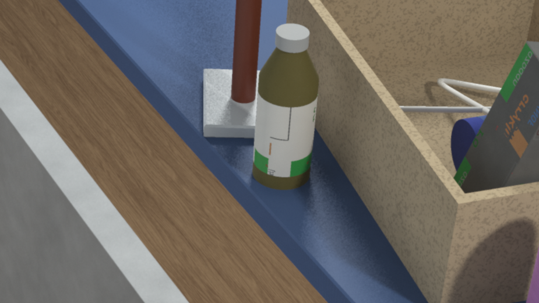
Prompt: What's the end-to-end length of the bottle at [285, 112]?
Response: ~0.16 meters.

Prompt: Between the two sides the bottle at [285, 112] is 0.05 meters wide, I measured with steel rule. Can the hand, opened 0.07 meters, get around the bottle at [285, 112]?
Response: Yes.

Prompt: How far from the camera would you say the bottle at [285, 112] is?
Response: ~1.12 meters.

